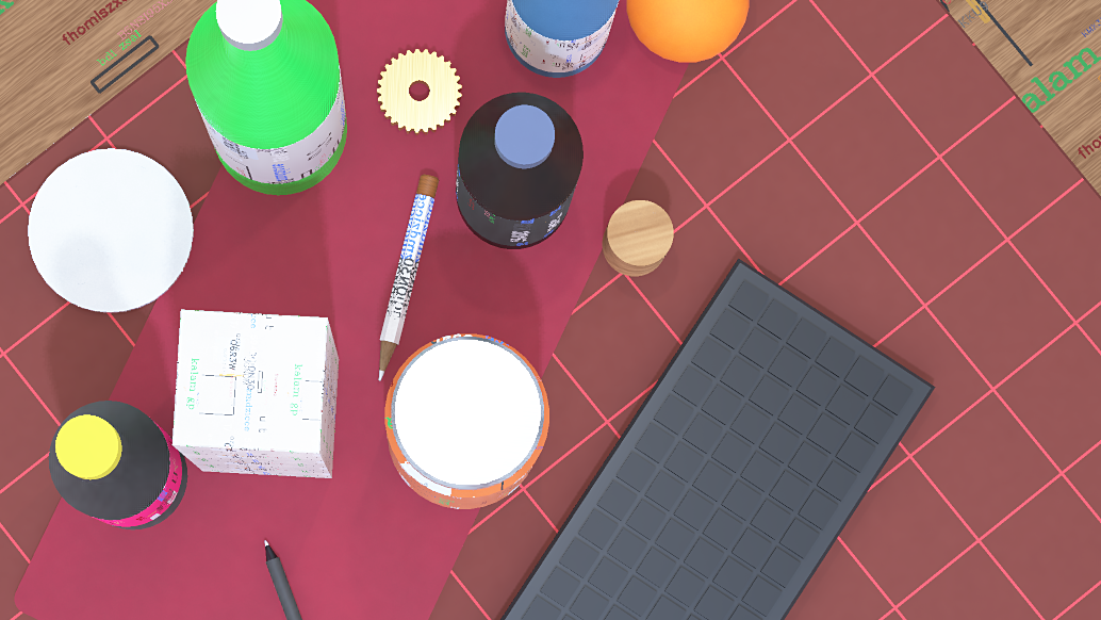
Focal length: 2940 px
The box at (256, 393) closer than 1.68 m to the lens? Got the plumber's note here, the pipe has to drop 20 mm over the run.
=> Yes.
